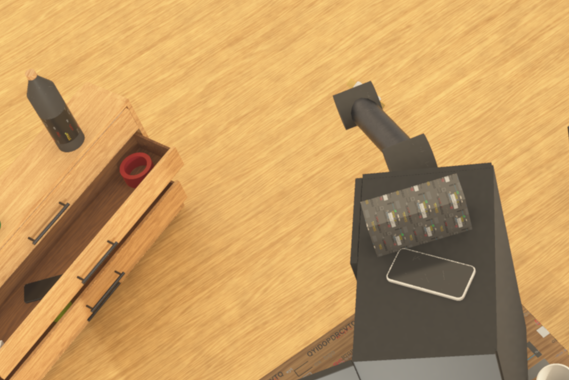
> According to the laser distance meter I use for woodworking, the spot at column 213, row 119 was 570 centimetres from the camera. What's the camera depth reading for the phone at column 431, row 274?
285 centimetres
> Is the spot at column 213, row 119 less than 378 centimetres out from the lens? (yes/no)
No
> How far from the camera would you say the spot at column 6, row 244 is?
463 centimetres
